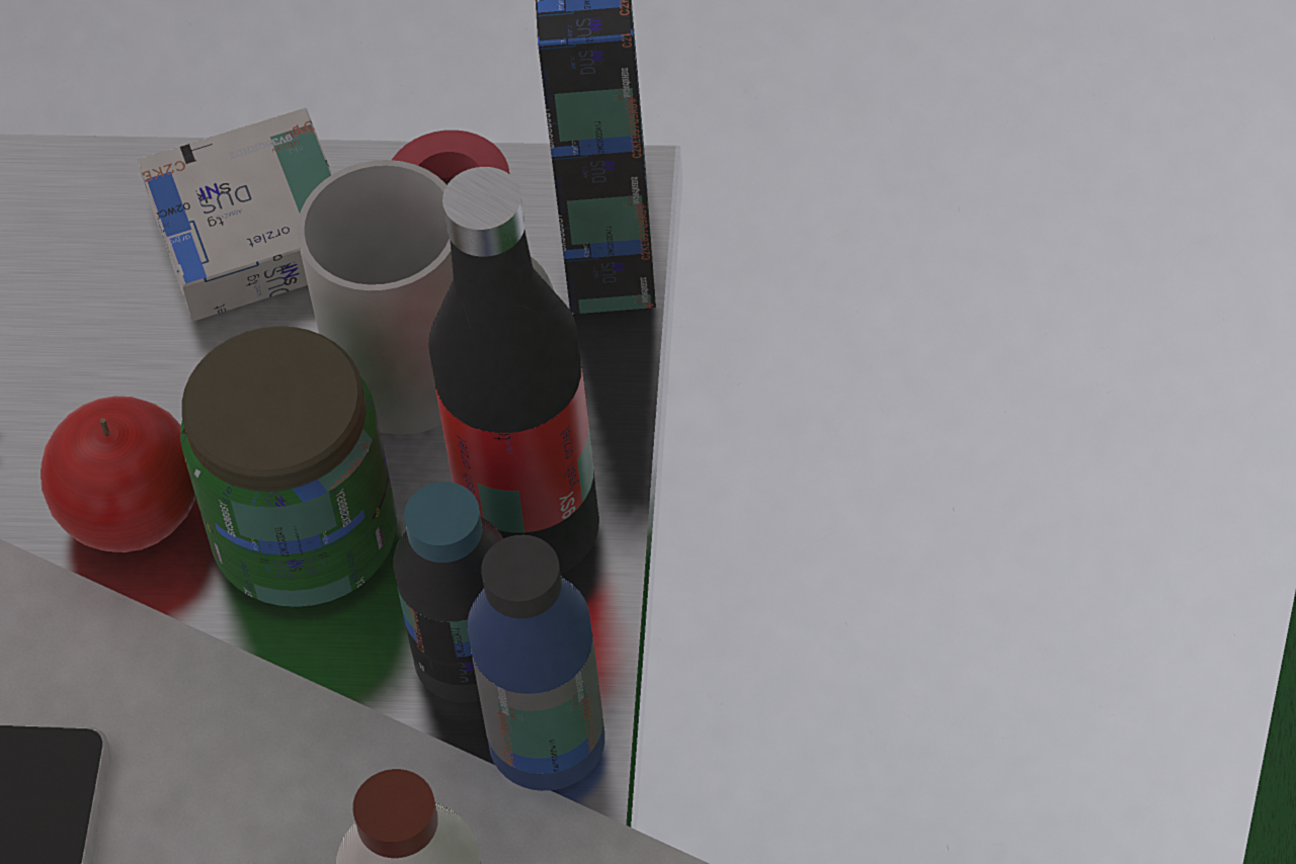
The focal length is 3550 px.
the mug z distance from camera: 1.56 m
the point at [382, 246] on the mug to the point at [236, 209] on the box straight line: 0.09 m
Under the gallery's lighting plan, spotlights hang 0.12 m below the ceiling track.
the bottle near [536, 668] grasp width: 0.05 m
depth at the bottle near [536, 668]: 1.38 m
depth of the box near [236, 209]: 1.6 m
